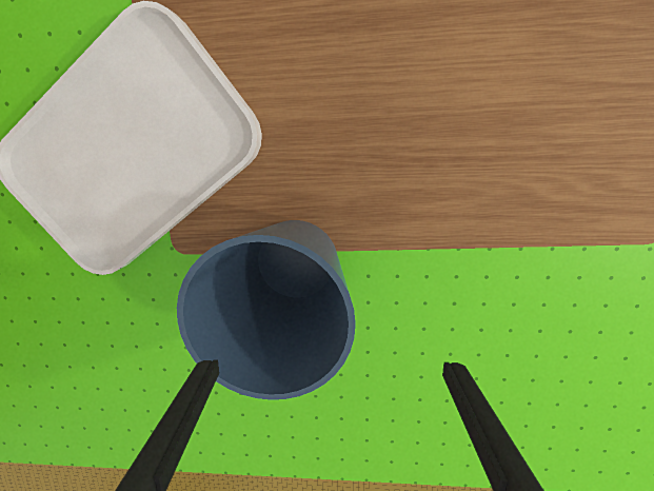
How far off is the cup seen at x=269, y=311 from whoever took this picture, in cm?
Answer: 22.8
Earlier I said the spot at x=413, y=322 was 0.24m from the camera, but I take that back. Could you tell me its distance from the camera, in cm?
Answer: 25.3
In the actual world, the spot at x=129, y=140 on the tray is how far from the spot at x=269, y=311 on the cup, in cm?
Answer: 13.9
